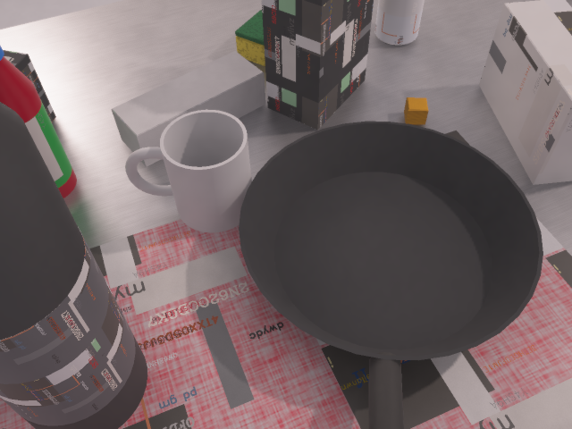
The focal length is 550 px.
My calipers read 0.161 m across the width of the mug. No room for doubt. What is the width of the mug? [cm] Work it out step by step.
Physical size = 16.1 cm (your figure)
So the width is 16.1 cm.
